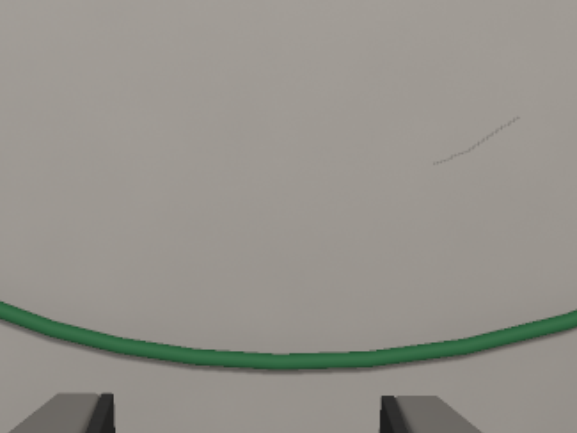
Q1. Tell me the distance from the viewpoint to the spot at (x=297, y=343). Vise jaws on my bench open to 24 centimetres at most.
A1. The z-distance from the camera to the spot at (x=297, y=343) is 22.9 centimetres.

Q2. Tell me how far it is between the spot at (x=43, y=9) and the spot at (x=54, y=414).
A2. In the real scene, the spot at (x=43, y=9) and the spot at (x=54, y=414) are separated by 12.2 centimetres, point to point.

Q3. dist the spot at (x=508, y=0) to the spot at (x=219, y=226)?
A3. The distance from the spot at (x=508, y=0) to the spot at (x=219, y=226) is 10.1 centimetres.

